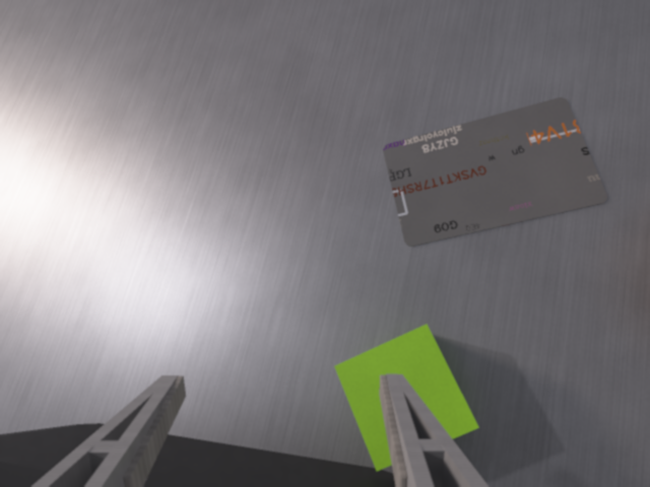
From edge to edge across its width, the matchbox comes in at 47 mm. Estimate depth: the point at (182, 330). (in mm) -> approx. 212 mm
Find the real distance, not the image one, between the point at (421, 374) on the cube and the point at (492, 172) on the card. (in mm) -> approx. 101 mm
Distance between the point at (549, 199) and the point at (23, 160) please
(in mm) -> approx. 300 mm
